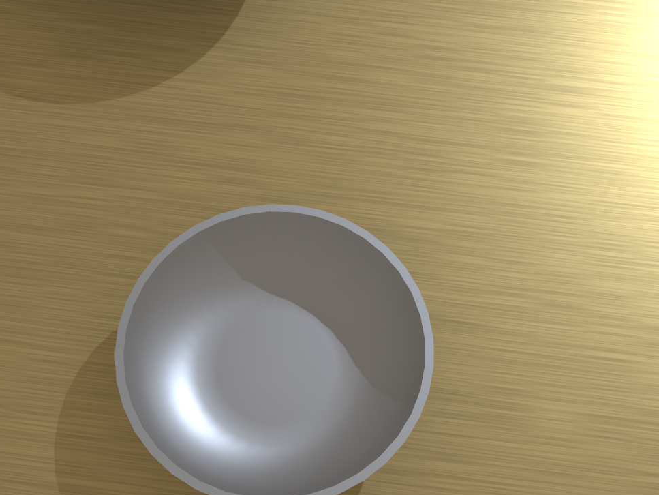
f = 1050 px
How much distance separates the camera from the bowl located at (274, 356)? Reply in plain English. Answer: The depth is 38.3 centimeters.
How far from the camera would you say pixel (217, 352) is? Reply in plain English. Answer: The camera is 38.3 centimeters from pixel (217, 352).
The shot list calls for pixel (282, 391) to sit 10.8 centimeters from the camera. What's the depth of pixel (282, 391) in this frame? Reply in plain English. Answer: Depth: 37.8 centimeters.
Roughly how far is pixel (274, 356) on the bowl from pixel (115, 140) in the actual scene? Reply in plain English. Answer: I'd say 11.4 centimeters.
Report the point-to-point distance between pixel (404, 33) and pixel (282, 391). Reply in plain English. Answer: Roughly 16.6 centimeters in a straight line.
